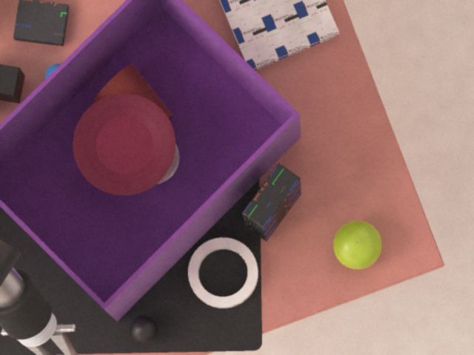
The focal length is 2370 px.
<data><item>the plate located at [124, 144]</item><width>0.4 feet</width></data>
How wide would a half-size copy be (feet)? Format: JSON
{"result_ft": 0.2}
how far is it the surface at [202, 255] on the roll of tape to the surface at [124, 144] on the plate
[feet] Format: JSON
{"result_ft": 0.6}
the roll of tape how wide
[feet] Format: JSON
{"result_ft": 0.3}
